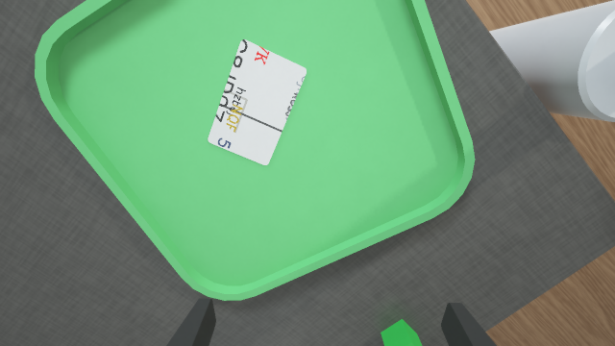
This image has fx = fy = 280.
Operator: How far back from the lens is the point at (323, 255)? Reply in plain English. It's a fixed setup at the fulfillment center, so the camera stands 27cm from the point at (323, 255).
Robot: 27cm.
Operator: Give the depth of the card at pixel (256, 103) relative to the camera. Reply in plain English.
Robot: It's 23cm away.
